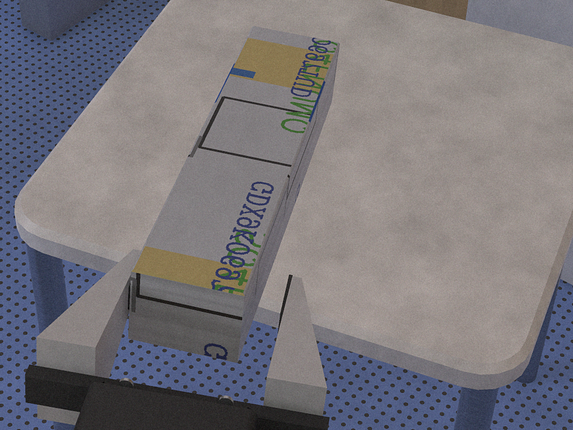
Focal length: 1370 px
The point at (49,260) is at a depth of 1146 millimeters.
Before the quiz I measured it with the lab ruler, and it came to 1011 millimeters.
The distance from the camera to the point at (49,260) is 1011 millimeters.
